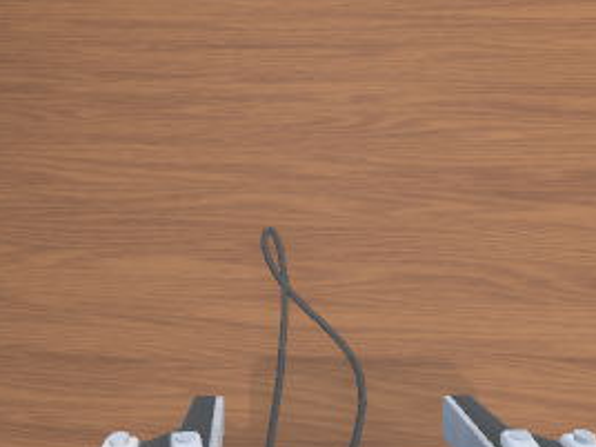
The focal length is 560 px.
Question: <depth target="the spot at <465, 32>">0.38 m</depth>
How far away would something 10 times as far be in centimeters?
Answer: 380 cm.

